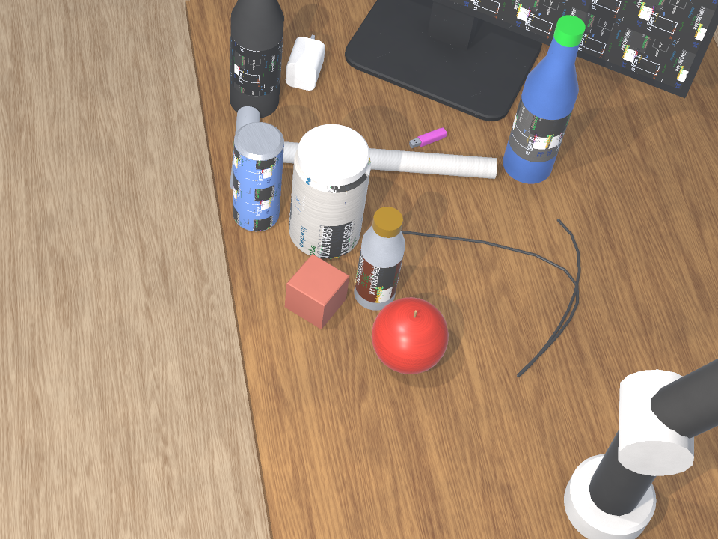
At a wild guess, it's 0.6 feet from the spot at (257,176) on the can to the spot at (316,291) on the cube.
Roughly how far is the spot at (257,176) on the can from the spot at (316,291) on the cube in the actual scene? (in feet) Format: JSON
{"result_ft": 0.5}

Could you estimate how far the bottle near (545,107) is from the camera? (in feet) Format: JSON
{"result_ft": 4.6}

